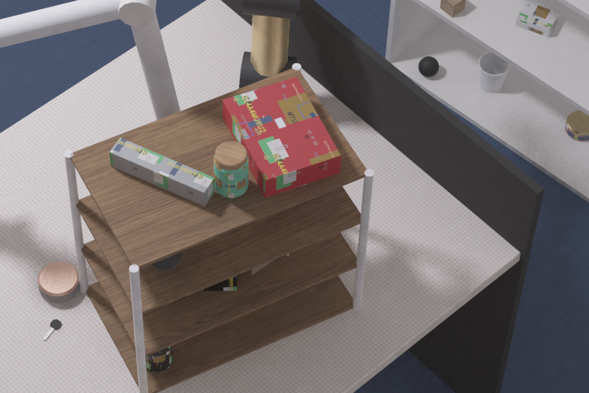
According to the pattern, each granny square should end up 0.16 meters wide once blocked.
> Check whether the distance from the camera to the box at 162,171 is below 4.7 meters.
yes
